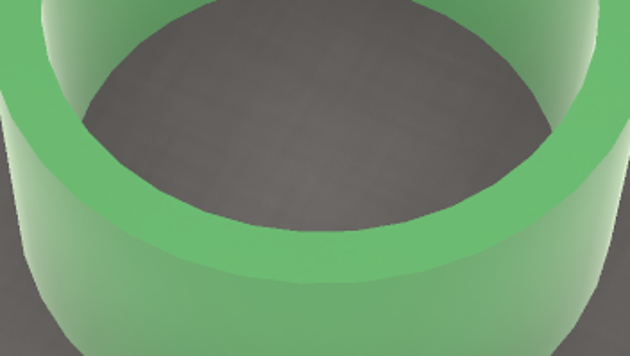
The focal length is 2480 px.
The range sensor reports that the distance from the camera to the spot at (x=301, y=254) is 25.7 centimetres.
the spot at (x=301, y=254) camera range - 25.7 centimetres
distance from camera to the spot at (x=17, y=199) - 28.9 centimetres
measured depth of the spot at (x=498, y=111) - 31.4 centimetres
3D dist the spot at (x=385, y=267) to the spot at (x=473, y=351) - 2.5 centimetres
